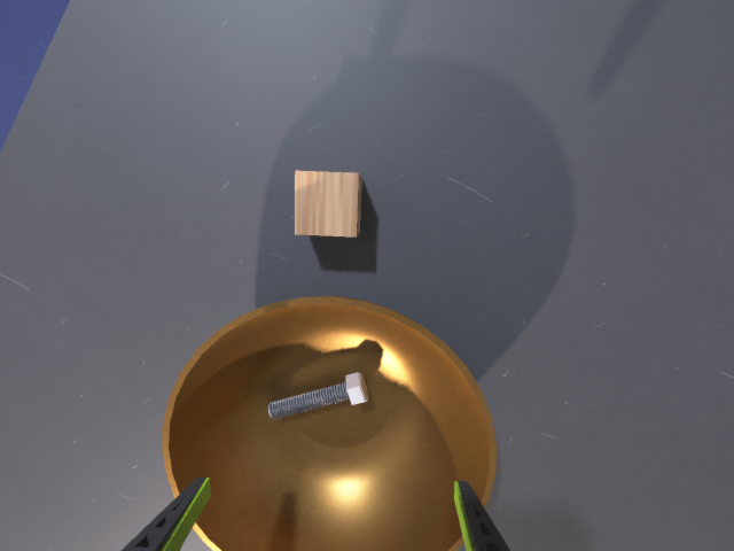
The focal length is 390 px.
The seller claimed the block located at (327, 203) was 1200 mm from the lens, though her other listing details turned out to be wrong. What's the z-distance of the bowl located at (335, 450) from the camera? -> about 235 mm
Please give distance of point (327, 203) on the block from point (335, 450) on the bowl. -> about 149 mm
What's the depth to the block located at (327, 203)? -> about 183 mm
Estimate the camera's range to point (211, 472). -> about 203 mm
